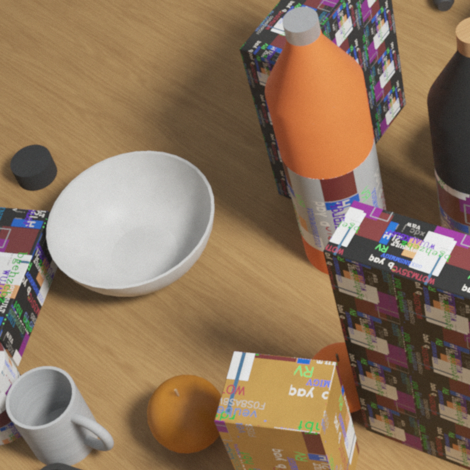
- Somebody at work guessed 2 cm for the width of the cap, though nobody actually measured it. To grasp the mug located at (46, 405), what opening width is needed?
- The true width of the mug located at (46, 405) is 6.6 cm.
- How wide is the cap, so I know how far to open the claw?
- For the cap, the width is 4.6 cm.
